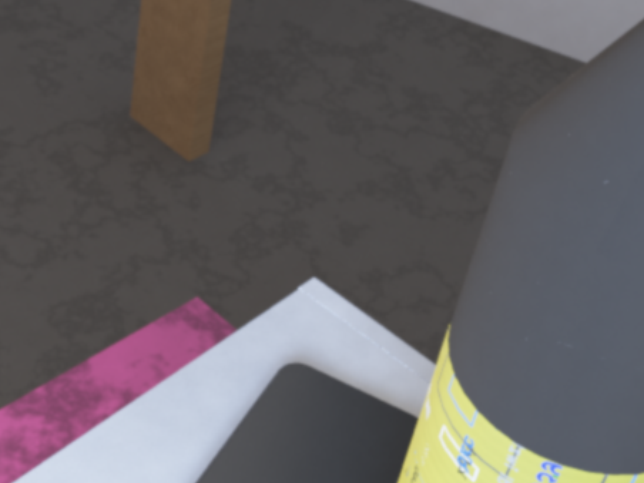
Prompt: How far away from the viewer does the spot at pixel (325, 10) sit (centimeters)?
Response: 318.6

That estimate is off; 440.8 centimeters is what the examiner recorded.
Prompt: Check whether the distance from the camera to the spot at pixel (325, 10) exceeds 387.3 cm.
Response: Yes

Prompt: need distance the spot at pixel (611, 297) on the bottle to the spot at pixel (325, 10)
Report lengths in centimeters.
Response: 396.7

